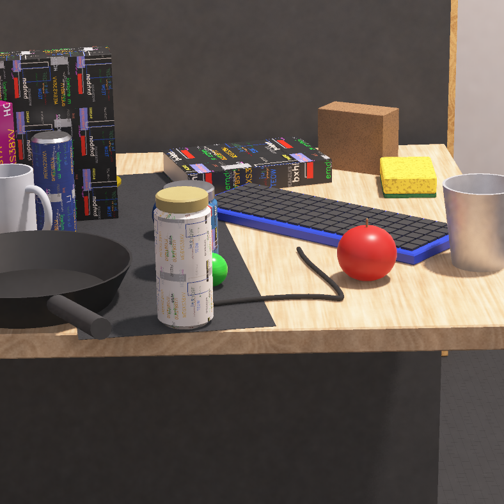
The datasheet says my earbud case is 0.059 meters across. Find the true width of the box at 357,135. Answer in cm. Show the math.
Distance: about 218.7 cm
Edges: (318, 134), (398, 142)
Size in the image = sqrt((398 - 318)^2 + (142 - 134)^2) = 80 px
Focal length: about 1500 px
Actual size = distance * size in the image / focal length = 218.7 * 80 / 1500 = 11.7 cm
